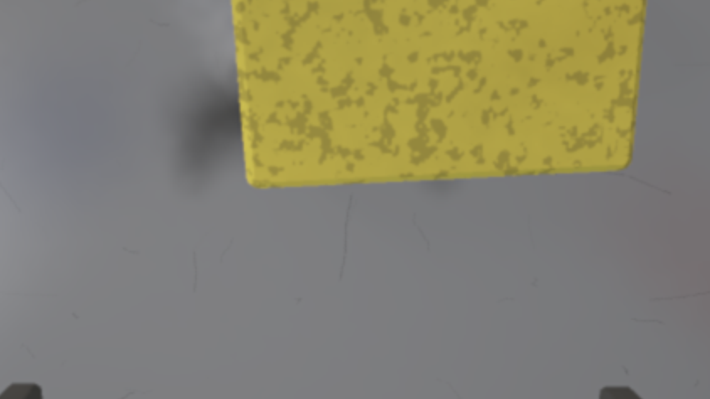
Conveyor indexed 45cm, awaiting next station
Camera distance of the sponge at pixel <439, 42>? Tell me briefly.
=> Looks like 14.6cm.
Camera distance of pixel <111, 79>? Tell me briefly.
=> Maybe 17.9cm.
